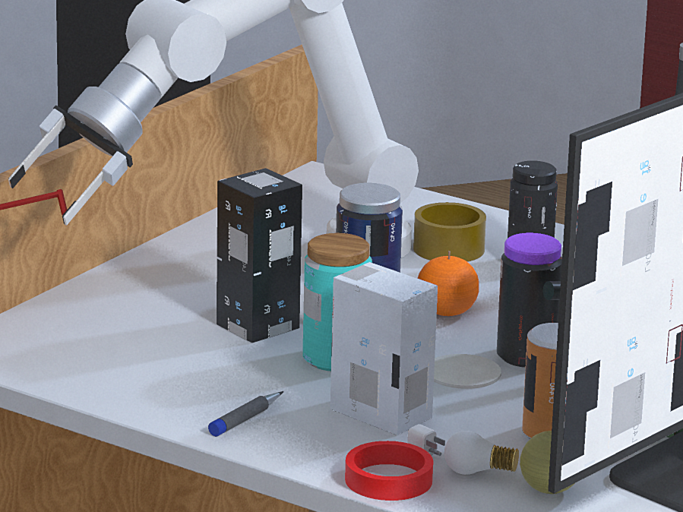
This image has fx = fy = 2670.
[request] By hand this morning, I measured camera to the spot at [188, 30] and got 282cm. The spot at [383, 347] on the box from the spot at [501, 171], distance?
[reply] 304cm
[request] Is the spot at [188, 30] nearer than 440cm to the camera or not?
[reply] yes
